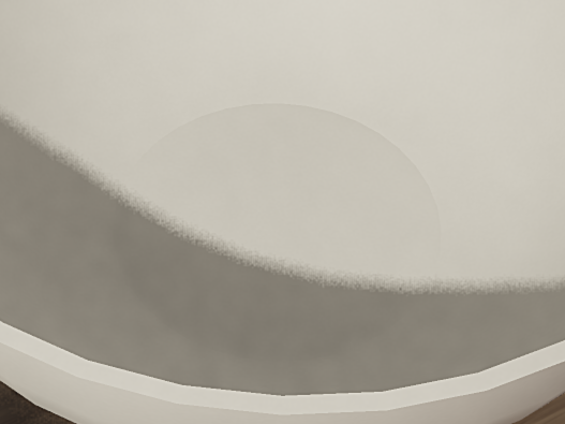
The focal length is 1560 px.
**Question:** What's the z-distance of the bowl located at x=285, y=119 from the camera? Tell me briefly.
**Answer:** Maybe 327 mm.

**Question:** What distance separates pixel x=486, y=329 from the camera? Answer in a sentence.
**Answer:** Its depth is about 289 mm.

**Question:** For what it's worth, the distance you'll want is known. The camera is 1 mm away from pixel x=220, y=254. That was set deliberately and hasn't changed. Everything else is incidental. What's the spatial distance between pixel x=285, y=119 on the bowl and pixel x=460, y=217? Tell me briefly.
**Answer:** Approximately 43 mm.

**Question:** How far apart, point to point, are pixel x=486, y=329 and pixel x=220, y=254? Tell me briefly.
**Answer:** About 54 mm apart.

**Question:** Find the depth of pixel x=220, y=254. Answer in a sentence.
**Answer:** About 304 mm, going by the photo. Is 1 mm a typo?

